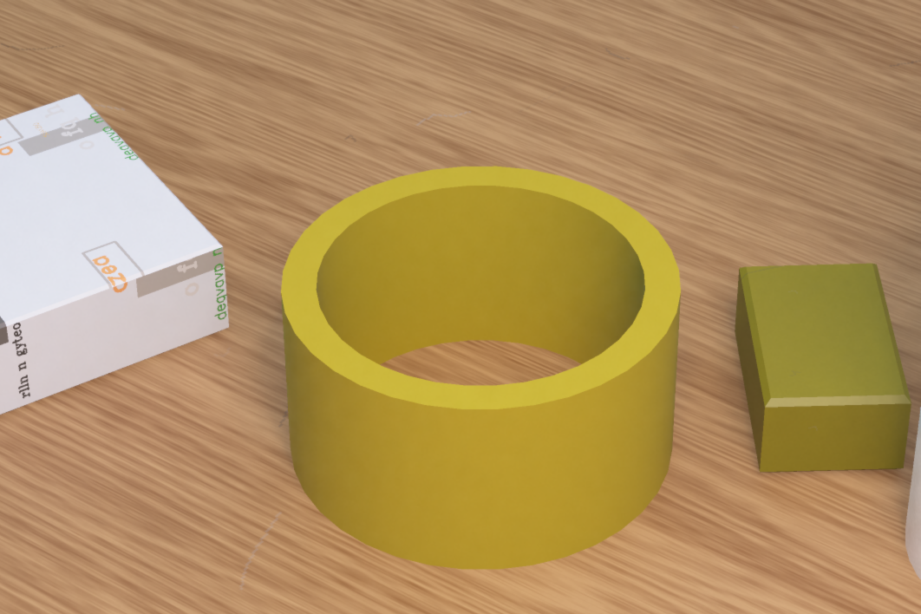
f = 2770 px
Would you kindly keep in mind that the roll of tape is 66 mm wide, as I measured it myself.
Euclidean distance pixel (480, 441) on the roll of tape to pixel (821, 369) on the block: 68 mm.
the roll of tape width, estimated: 66 mm.
